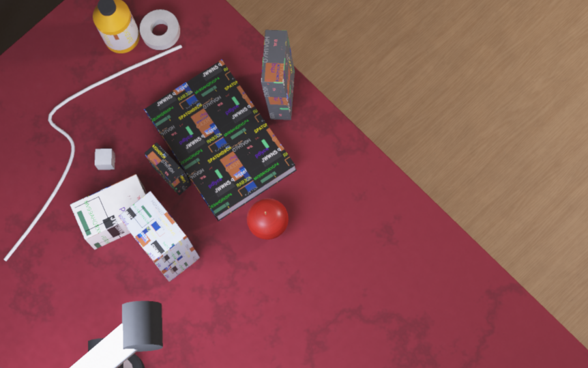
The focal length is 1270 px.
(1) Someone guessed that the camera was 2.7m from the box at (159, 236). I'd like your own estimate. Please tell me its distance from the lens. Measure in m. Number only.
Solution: 2.03
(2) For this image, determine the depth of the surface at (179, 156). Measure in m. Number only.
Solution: 2.2
